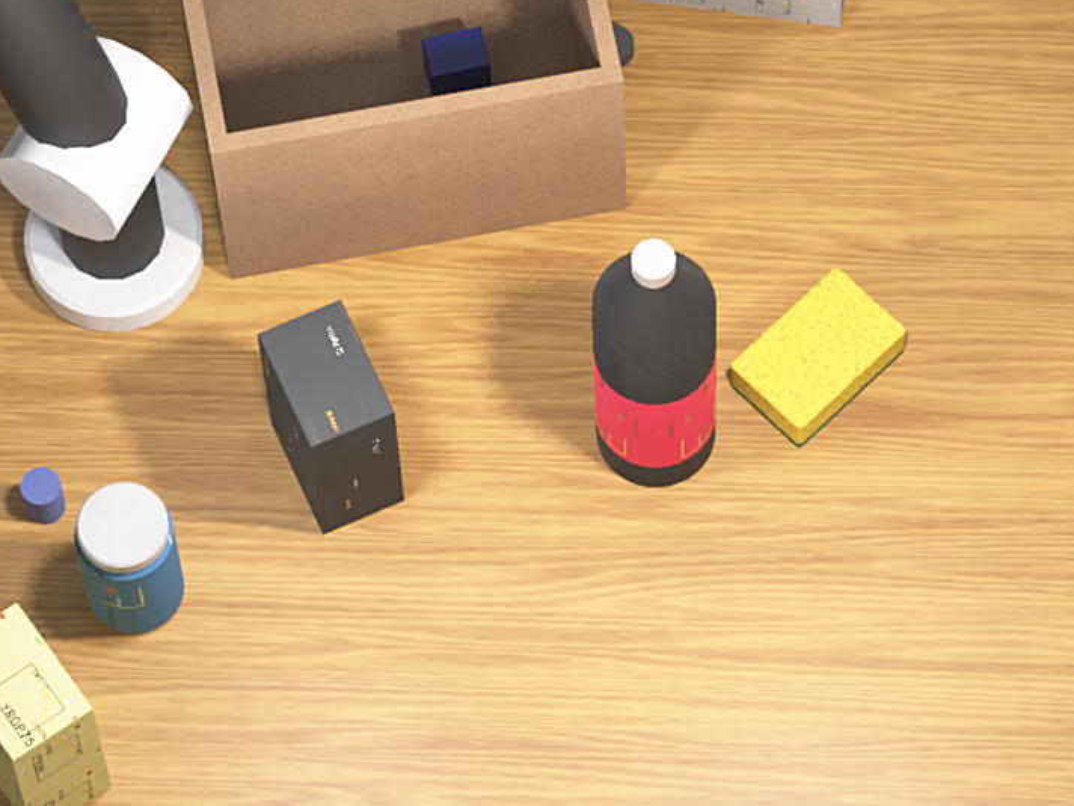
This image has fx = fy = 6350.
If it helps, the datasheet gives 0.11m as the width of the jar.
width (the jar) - 0.11m.
